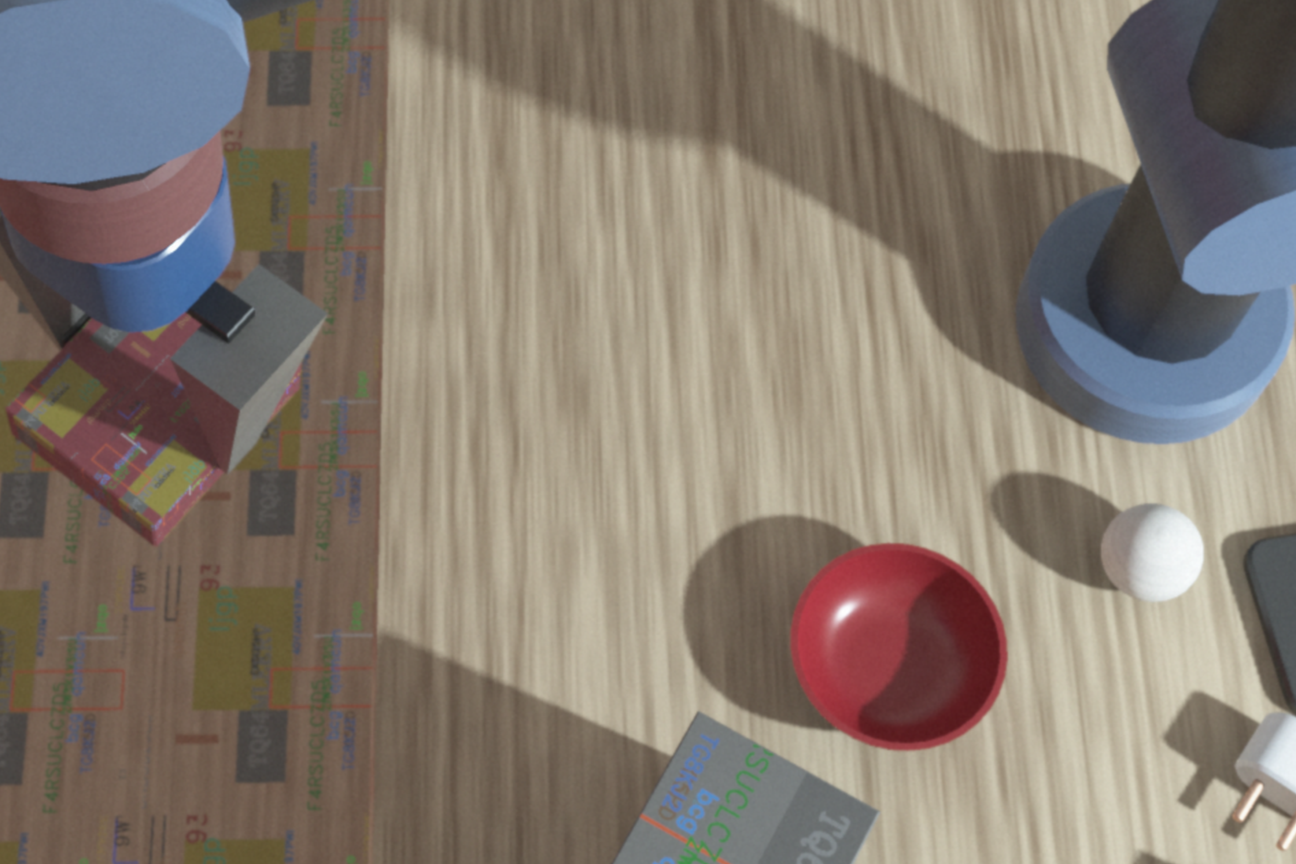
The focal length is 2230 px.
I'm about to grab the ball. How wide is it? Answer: about 1.5 inches
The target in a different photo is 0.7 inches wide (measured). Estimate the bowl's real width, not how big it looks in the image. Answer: about 3.4 inches
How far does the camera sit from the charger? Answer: about 33.9 inches
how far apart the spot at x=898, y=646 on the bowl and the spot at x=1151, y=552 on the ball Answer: about 4.2 inches
